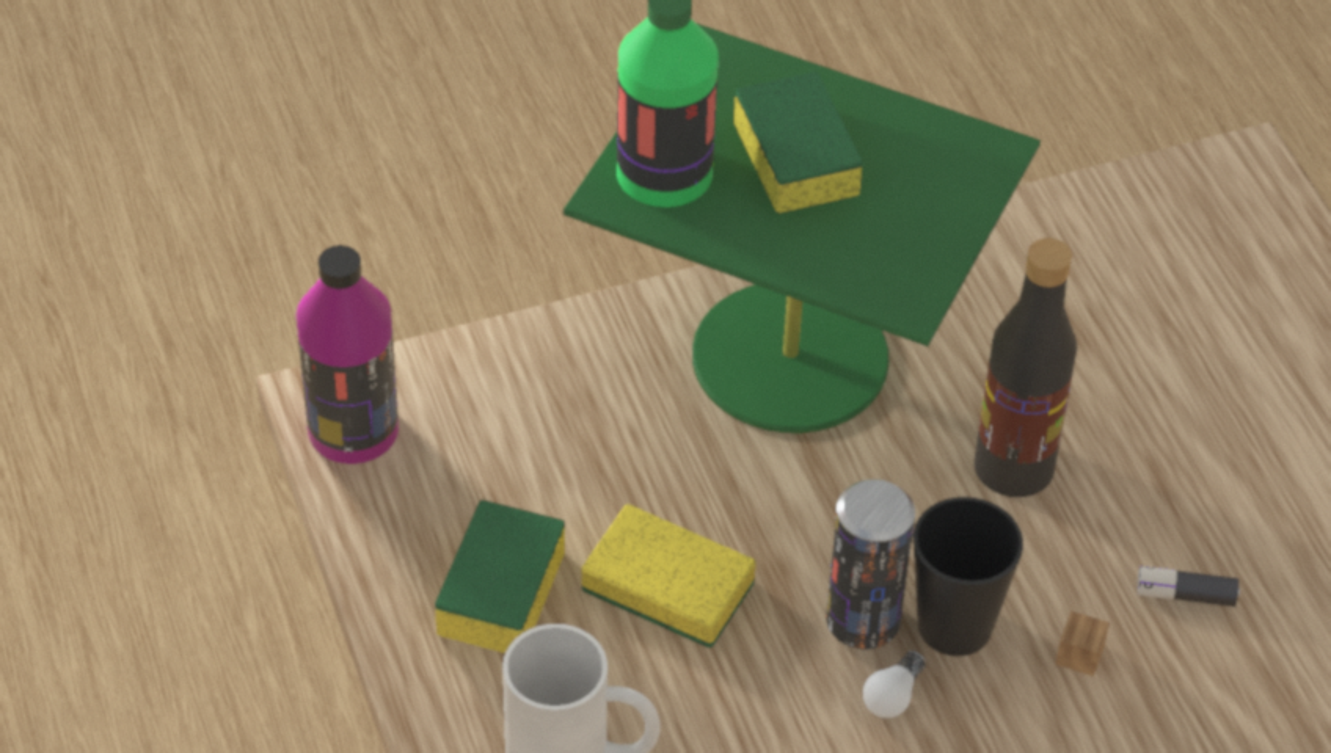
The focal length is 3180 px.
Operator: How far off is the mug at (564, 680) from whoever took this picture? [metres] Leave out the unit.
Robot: 2.15
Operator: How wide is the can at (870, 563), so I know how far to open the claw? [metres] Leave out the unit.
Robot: 0.05
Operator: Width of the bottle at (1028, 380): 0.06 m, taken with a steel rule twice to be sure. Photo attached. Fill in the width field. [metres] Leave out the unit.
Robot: 0.06
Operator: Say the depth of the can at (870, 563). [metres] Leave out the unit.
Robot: 2.18
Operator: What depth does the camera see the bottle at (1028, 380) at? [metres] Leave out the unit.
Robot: 2.26
